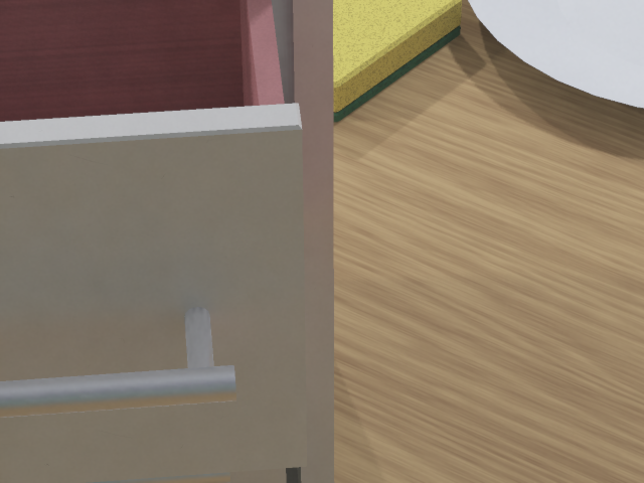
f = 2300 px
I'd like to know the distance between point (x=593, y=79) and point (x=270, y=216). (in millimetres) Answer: 522
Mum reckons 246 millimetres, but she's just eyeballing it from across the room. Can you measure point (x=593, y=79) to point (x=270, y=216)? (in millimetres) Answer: 522
